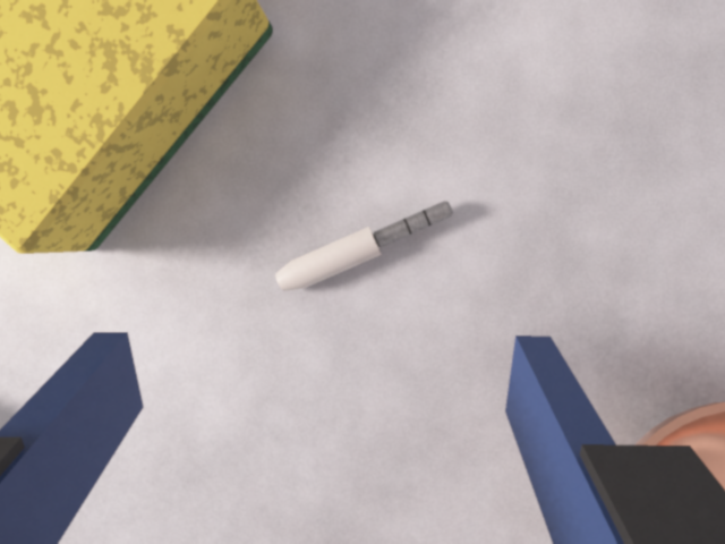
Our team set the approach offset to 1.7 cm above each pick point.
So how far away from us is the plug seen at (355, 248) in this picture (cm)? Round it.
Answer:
19 cm
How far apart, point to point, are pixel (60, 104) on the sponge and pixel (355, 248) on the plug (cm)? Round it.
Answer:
10 cm
